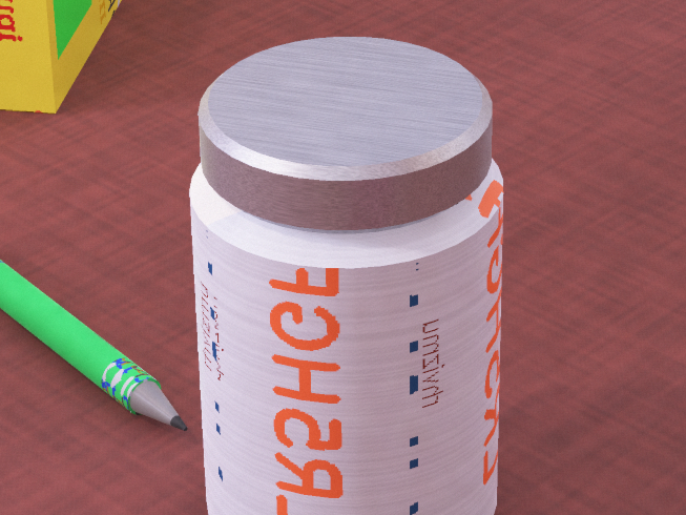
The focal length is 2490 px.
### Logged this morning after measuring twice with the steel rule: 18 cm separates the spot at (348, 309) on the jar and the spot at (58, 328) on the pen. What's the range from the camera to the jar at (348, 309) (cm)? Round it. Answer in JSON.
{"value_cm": 64}

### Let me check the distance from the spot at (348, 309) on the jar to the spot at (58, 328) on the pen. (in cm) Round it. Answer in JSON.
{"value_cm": 18}

